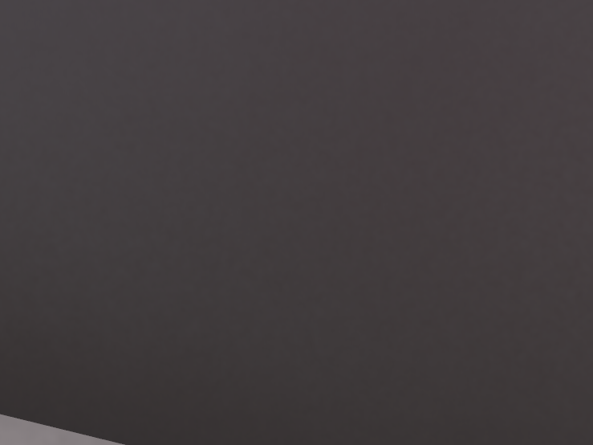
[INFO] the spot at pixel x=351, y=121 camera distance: 25 centimetres.
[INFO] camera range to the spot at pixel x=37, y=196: 28 centimetres.
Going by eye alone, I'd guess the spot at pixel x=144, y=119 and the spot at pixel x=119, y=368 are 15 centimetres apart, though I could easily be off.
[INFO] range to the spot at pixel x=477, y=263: 24 centimetres.
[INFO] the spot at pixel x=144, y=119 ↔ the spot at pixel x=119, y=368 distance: 4 centimetres.
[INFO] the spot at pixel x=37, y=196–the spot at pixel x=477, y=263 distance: 8 centimetres.
